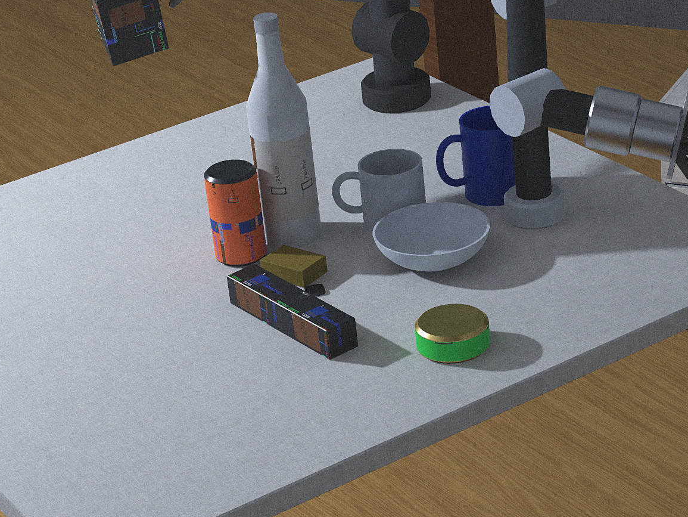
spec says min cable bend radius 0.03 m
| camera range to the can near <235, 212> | 2.6 m |
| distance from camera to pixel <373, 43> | 2.99 m |
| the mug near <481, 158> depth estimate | 2.69 m |
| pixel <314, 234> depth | 2.68 m |
